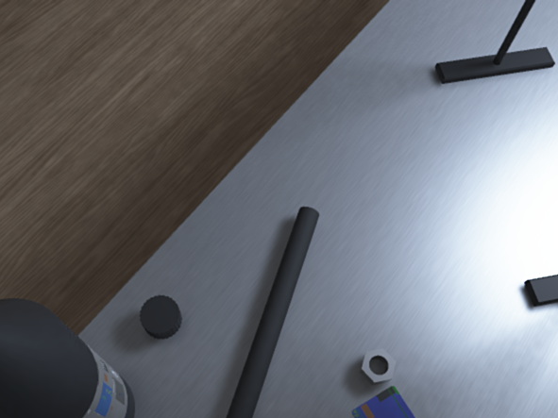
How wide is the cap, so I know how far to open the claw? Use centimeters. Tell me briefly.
roughly 4.1 cm
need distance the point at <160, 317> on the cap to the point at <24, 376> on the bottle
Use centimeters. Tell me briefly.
Just about 26.1 cm.
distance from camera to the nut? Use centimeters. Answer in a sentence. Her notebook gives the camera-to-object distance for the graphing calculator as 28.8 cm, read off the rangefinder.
The depth is 60.2 cm.
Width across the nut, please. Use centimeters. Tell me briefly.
About 3.6 cm.
